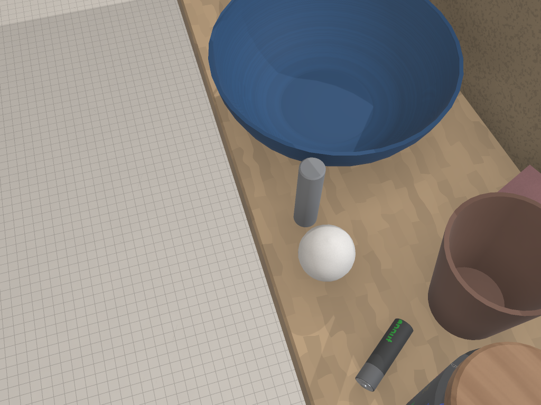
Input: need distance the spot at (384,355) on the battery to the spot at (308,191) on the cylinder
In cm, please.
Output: roughly 11.8 cm
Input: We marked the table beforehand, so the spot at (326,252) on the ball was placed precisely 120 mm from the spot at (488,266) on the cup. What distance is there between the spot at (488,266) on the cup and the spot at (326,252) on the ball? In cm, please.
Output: 12 cm
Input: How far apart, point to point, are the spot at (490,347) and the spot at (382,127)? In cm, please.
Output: roughly 24.6 cm
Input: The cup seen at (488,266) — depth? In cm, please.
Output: roughly 41.8 cm
